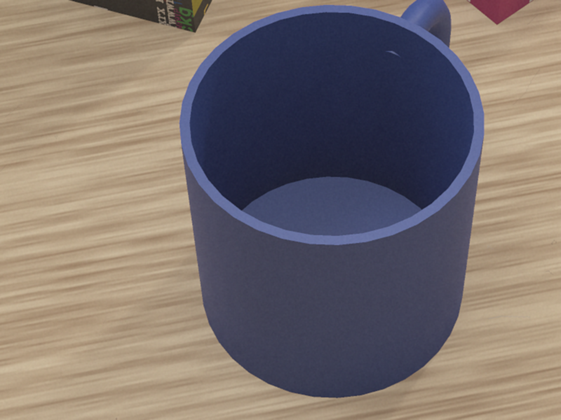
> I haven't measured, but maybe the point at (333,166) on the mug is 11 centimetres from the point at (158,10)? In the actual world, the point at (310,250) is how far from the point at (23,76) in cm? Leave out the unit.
19.6
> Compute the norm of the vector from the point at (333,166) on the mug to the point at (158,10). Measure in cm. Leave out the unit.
10.1
